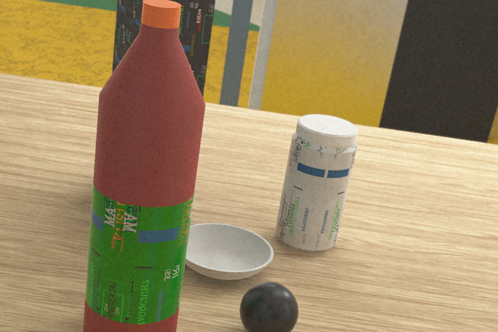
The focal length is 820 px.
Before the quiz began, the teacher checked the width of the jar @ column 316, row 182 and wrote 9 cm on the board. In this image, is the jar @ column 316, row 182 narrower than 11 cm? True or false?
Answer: true
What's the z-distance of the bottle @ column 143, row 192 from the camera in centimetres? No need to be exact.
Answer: 82 cm
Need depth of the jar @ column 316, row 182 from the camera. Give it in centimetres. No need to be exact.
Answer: 115 cm
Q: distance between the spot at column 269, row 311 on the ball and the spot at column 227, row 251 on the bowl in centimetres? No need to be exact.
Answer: 23 cm
